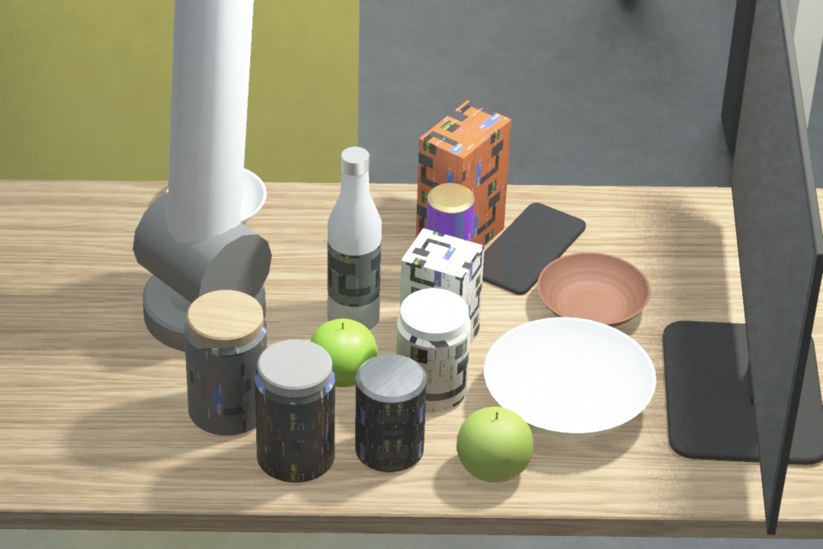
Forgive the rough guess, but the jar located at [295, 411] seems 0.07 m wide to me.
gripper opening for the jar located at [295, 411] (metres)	0.08
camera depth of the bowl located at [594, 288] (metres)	2.65
